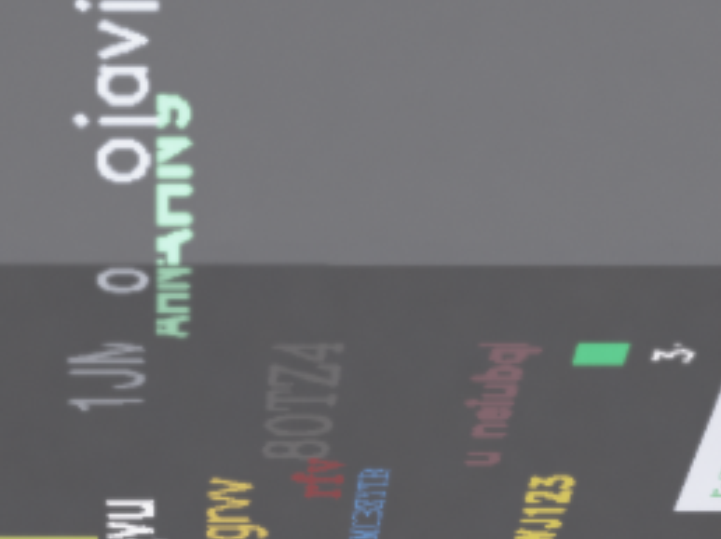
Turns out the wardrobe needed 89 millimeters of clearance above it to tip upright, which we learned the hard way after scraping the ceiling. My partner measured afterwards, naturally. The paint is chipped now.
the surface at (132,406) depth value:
157 millimeters
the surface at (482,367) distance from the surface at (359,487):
16 millimeters
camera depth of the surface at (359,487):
167 millimeters
